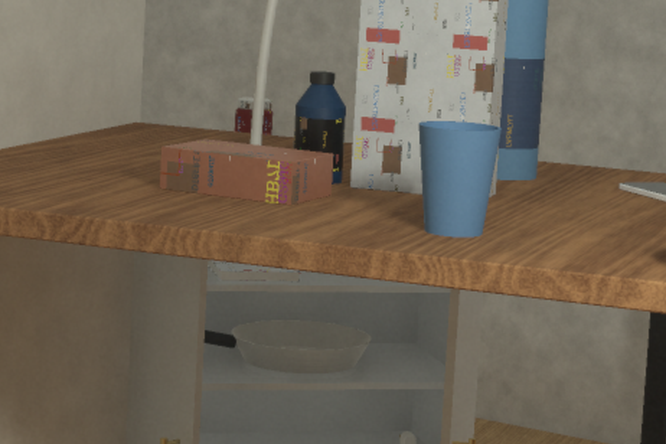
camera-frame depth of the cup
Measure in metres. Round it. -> 2.1
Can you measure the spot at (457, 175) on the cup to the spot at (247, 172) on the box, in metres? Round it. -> 0.3
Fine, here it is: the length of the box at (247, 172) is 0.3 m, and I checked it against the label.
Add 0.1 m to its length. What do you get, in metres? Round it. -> 0.4
